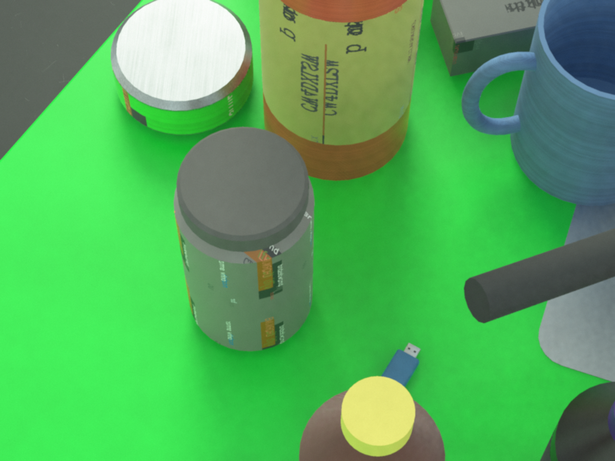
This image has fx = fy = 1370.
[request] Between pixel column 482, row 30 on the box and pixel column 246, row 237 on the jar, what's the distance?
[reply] 0.254 m
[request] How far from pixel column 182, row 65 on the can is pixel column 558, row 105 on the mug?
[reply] 0.224 m
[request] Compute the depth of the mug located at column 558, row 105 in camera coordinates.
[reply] 0.743 m
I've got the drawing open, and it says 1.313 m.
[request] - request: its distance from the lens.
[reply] 1.313 m
